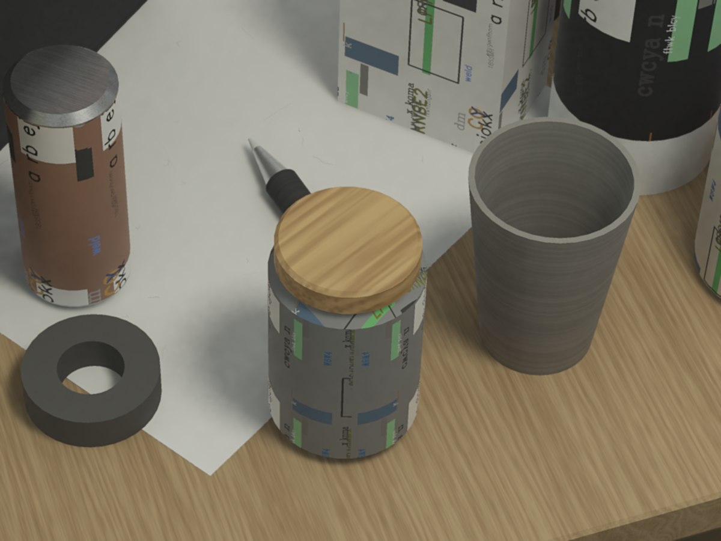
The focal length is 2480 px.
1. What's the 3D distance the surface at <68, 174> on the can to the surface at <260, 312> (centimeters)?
I'd say 13.2 cm.
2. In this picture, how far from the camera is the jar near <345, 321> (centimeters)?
Estimated at 108 cm.
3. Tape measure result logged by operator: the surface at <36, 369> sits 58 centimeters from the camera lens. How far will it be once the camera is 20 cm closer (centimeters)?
Going by the figure you gave, it's 38 cm.
